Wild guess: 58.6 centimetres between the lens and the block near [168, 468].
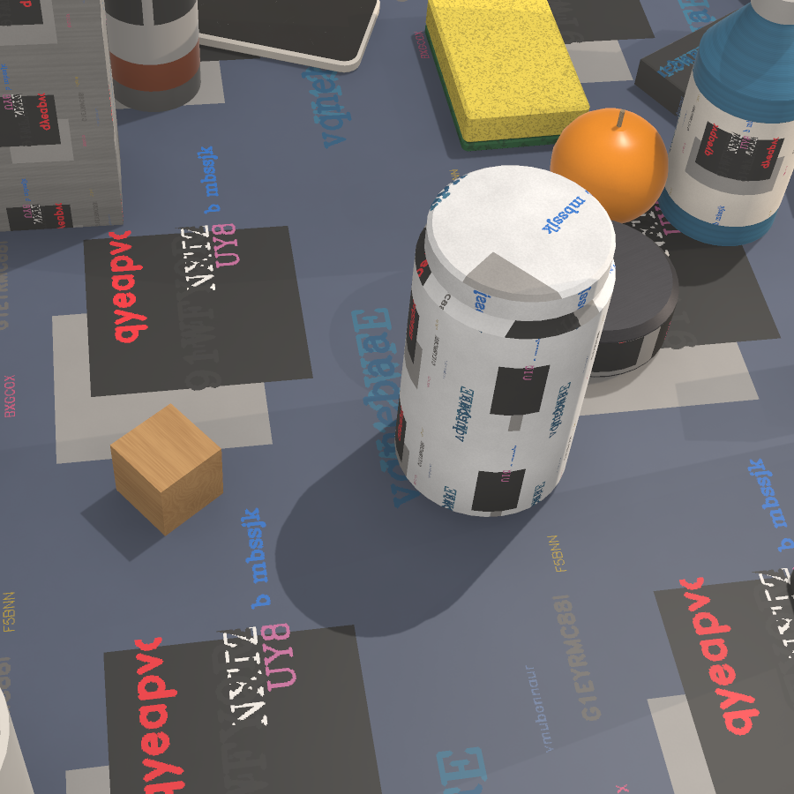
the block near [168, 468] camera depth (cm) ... 64.6
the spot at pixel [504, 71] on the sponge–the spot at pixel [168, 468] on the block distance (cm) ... 33.1
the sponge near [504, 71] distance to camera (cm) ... 83.9
